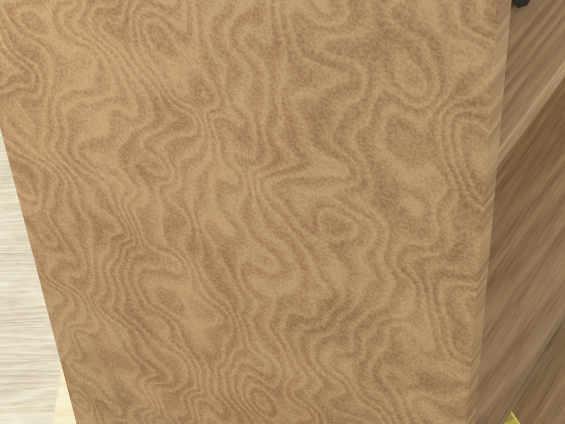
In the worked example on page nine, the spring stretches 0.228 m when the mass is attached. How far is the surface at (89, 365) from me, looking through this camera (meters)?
The camera depth at the surface at (89, 365) is 0.679 m.
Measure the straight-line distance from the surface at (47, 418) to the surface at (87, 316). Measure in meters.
Measured point to point, the surface at (47, 418) and the surface at (87, 316) are 1.377 m apart.
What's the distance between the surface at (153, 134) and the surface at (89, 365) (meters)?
In the real scene, the surface at (153, 134) and the surface at (89, 365) are separated by 0.194 m, point to point.
